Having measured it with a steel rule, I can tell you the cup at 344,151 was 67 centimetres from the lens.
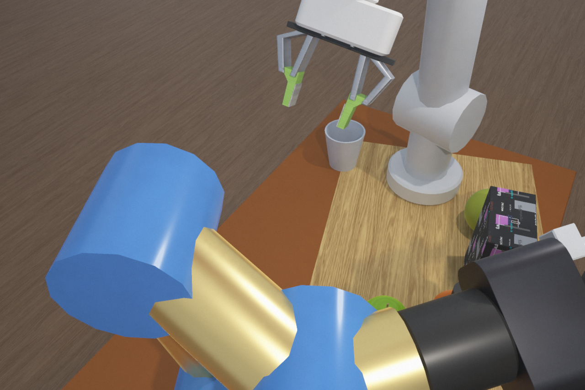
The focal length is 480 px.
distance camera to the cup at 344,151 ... 67 centimetres.
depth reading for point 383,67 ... 38.5 centimetres.
